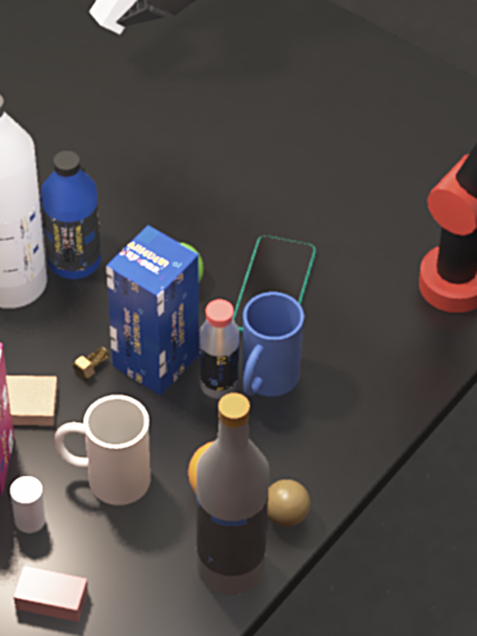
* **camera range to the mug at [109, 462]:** 2.22 m
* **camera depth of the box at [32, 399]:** 2.35 m
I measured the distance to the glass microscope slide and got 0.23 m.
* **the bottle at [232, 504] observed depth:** 2.08 m
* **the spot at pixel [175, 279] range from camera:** 2.26 m
